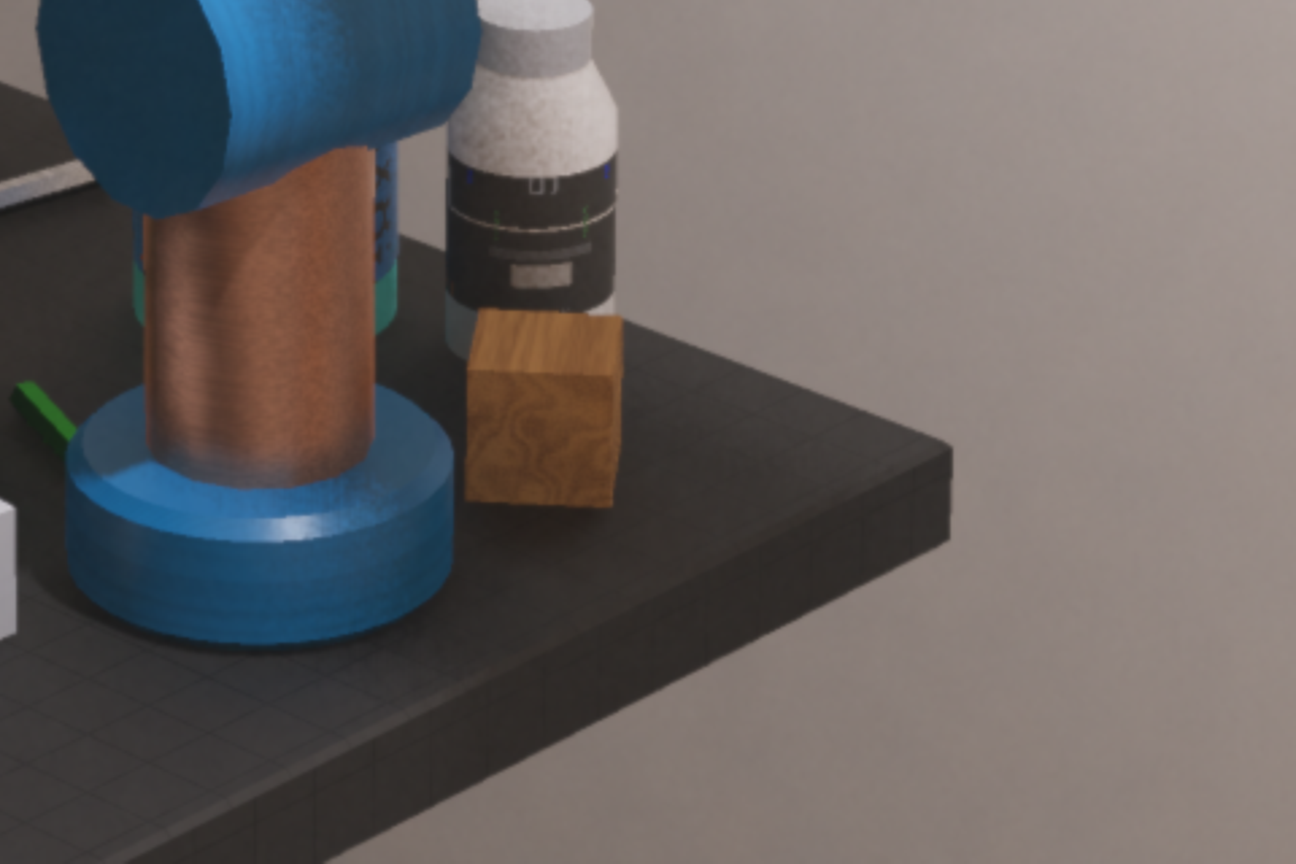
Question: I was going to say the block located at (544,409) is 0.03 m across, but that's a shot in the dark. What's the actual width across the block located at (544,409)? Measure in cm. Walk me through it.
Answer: Depth ≈ 176.8 cm
Endpoints: (469, 404), (620, 411)
Size in the image = √((620 - 469)² + (411 - 404)²) = 151 px
Focal length ≈ 7170 px
Actual size = depth × size in the image / focal length = 176.8 × 151 / 7170 = 3.7 cm
